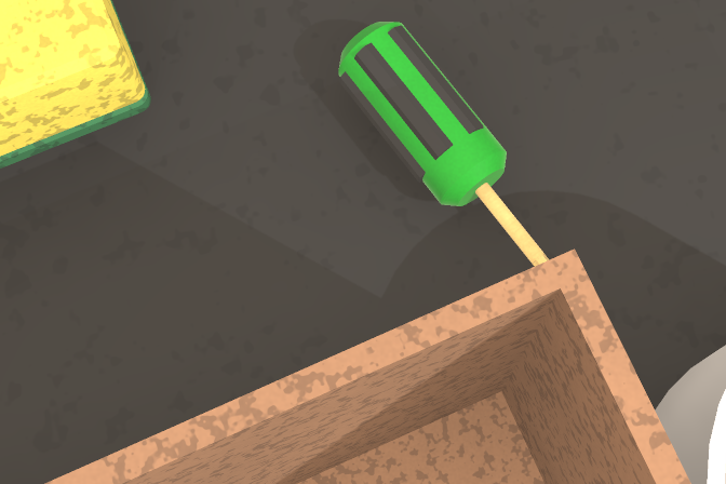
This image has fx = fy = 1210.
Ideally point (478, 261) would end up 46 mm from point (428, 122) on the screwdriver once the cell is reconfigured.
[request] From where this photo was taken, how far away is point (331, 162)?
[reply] 303 mm
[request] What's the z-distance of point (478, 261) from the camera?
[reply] 295 mm
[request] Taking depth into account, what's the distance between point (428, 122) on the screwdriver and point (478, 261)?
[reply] 37 mm
